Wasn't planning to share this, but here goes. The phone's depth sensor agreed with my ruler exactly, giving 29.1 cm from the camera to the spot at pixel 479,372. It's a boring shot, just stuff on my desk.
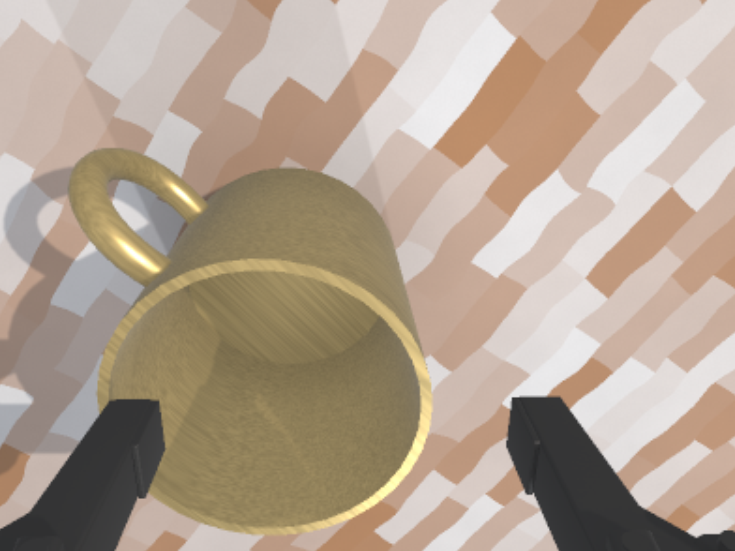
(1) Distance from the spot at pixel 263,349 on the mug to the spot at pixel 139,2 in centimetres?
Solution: around 15.8 cm
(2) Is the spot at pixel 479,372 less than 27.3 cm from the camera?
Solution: nope
